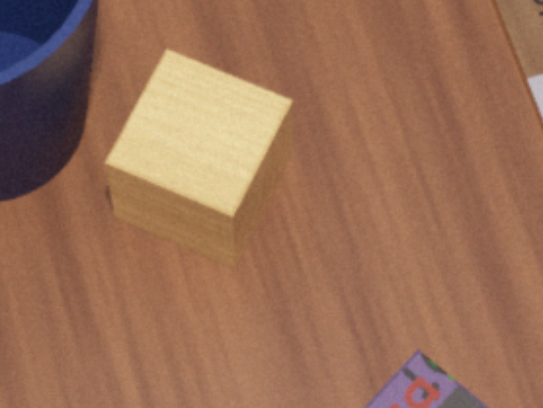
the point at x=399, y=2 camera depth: 53.5 cm
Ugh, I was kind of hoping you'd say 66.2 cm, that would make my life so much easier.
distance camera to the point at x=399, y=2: 53.5 cm
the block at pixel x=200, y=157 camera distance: 47.5 cm
